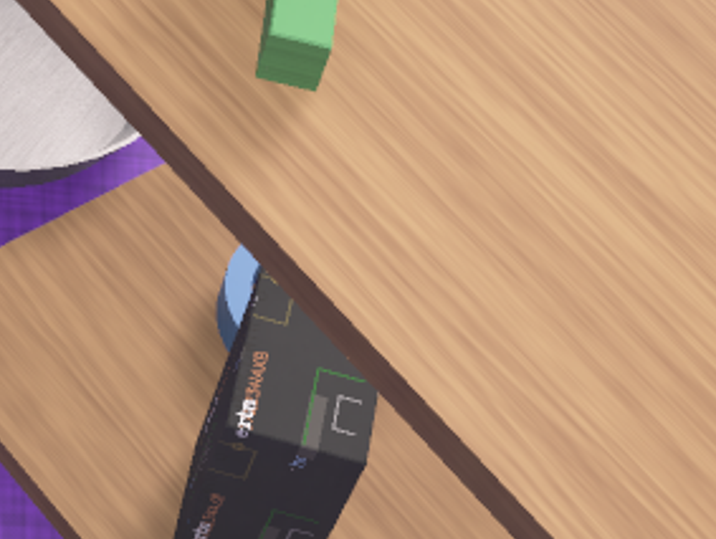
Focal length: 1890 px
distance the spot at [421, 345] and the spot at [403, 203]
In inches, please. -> Around 2.5 inches.
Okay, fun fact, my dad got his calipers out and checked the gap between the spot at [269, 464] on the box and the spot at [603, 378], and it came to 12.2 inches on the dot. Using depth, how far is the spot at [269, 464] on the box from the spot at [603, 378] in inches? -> 12.2 inches.
